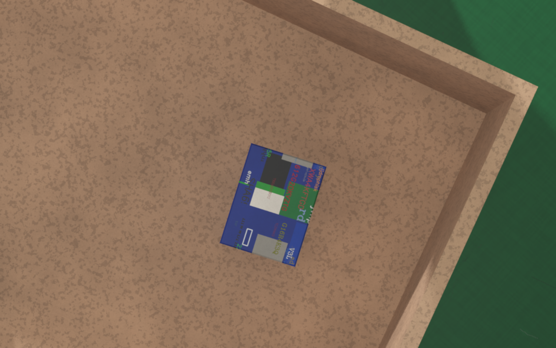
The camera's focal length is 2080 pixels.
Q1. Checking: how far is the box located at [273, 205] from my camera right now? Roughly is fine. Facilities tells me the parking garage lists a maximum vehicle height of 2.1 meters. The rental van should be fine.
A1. Maybe 1.3 meters.

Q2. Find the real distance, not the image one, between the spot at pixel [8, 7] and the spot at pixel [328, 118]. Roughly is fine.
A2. ~0.2 meters

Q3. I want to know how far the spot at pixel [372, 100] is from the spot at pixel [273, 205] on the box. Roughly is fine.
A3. Approximately 0.1 meters.

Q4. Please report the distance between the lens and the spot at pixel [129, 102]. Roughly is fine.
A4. About 1.4 meters from the camera.

